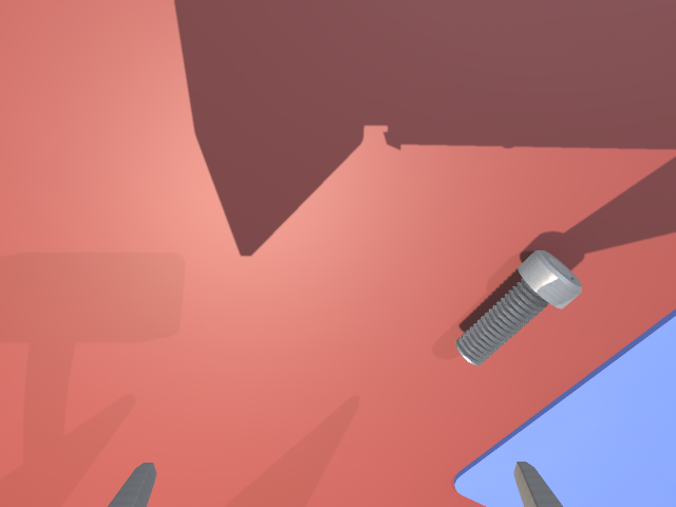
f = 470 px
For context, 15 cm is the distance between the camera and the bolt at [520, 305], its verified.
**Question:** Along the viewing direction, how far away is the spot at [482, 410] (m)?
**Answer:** about 0.194m

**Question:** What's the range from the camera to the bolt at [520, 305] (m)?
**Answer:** 0.15m

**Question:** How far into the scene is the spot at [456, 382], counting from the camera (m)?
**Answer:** about 0.186m

